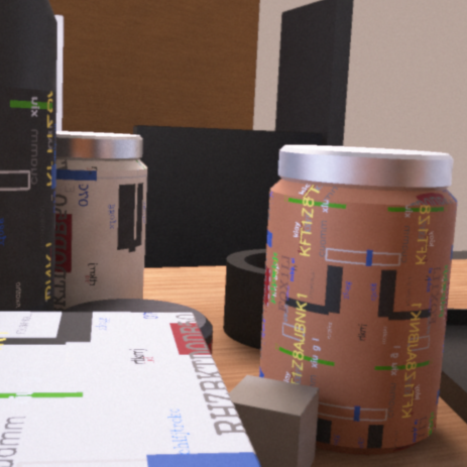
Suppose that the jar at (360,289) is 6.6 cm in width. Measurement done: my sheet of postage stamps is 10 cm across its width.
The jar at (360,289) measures 6.6 cm across.
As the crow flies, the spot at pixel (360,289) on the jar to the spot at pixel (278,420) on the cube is 5.2 cm.
